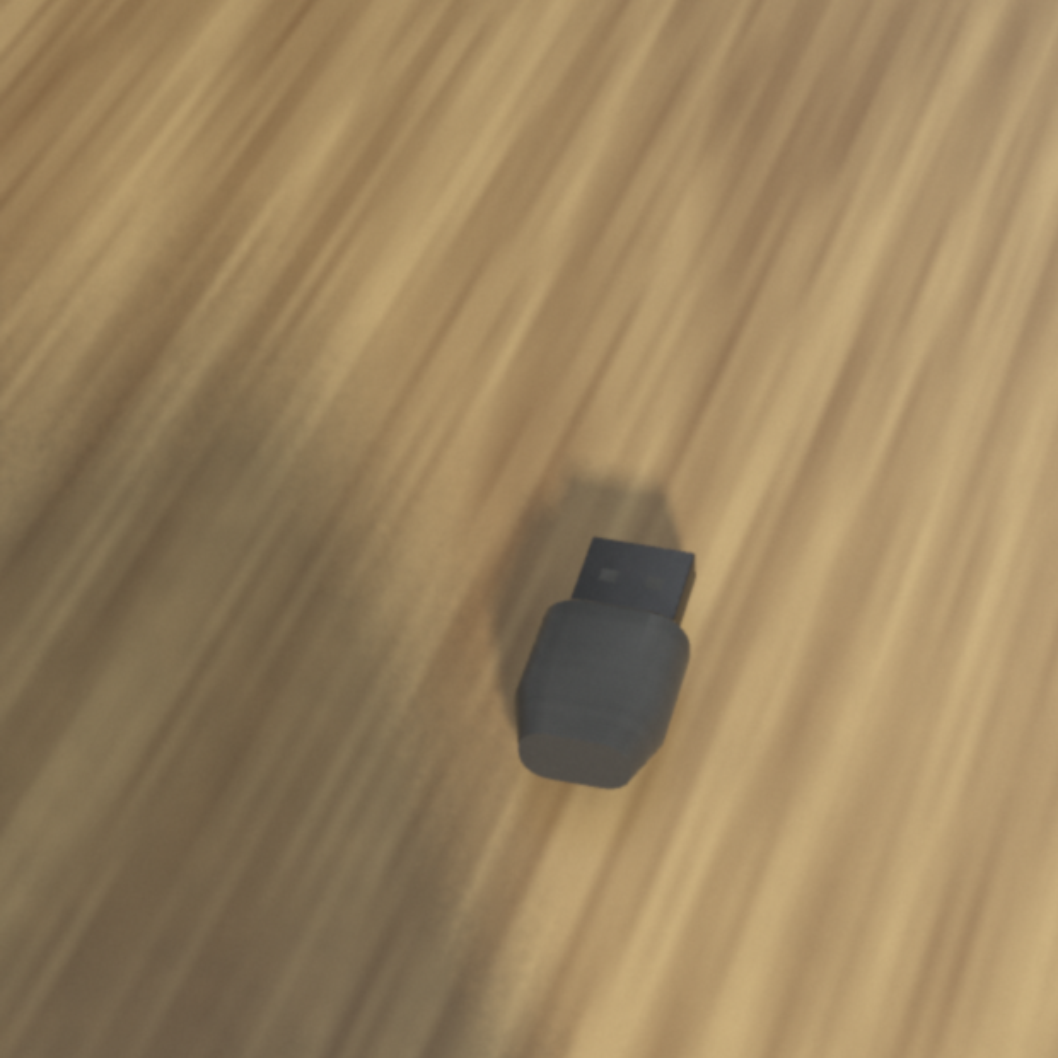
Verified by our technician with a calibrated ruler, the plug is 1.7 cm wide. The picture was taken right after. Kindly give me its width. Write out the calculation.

Actual span = 1.7 cm (as stated)
Answer: 1.7 cm
